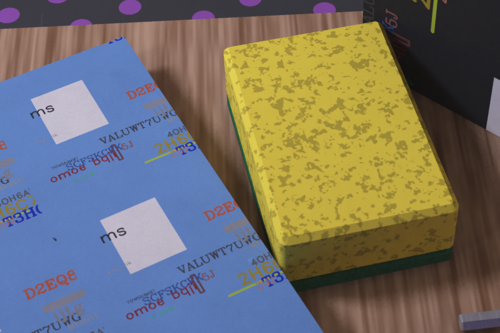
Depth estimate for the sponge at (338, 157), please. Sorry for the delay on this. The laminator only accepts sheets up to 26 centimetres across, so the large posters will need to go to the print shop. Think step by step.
Actual size ≈ 6.3 cm
Endpoints: (249, 179), (426, 128)
Apparent size = √((426 − 249)² + (179 − 128)²) = 184 px
Focal length ≈ 1230 px
Depth = focal length × actual size / apparent size = 1230 × 6.3 / 184 = 42.1 cm
